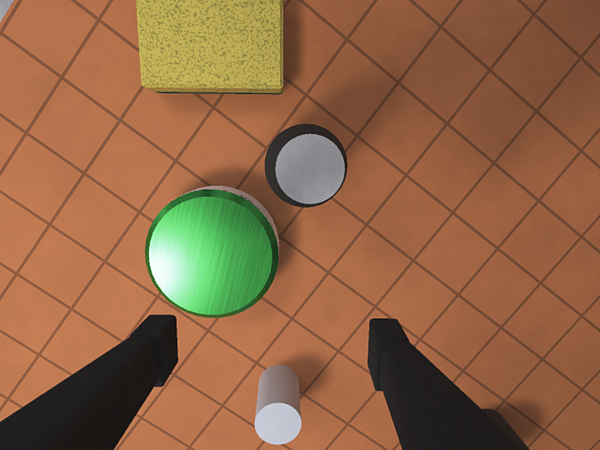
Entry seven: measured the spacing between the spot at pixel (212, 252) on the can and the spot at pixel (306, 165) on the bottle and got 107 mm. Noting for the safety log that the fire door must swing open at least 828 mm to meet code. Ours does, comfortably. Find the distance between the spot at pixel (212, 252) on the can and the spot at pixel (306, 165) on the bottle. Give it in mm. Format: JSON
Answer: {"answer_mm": 107}
